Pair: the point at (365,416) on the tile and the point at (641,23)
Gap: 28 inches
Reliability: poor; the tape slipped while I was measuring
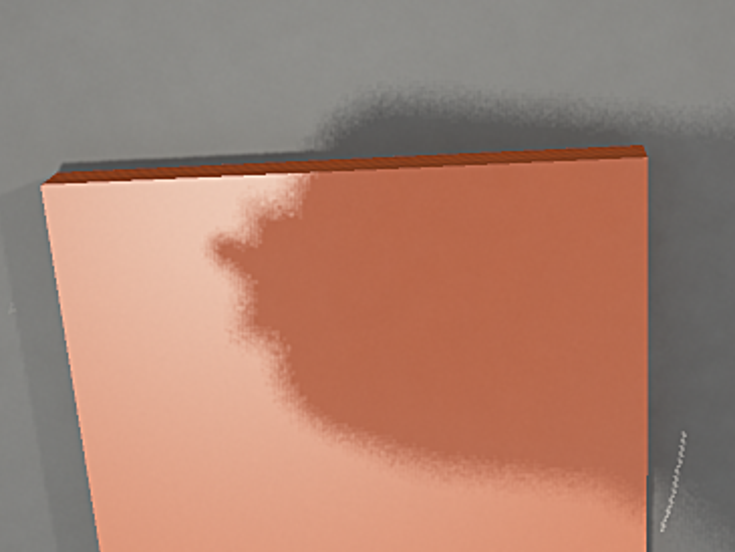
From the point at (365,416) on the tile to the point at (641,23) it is 3 inches.
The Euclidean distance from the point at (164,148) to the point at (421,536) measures 3 inches.
